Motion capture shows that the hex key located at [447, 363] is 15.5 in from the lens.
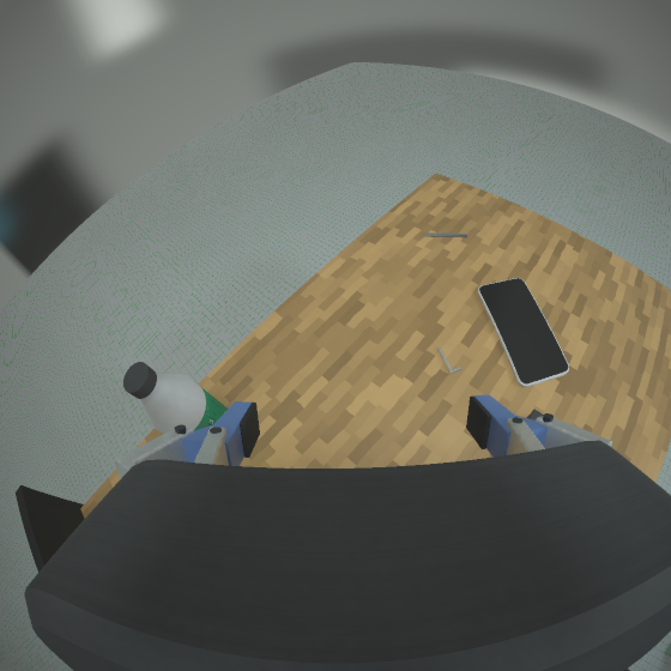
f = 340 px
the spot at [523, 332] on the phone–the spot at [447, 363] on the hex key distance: 4.4 in
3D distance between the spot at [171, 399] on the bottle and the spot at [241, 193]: 101.4 in
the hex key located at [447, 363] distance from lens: 15.5 in
